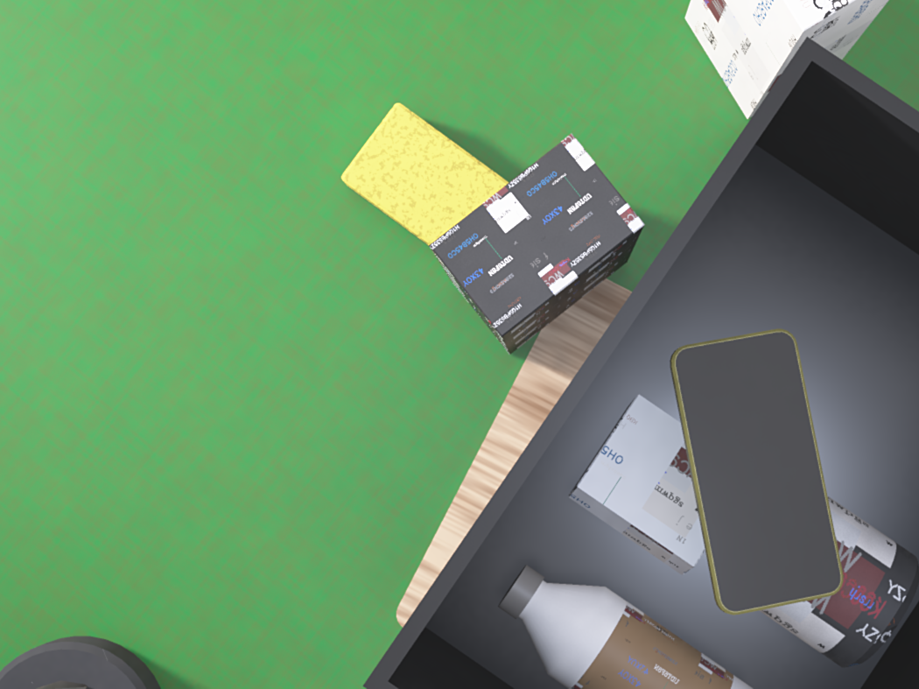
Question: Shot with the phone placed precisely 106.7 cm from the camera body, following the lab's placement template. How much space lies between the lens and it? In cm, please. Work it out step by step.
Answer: Distance from the camera ≈ 106.7 cm (as stated)
Answer: 106.7 cm
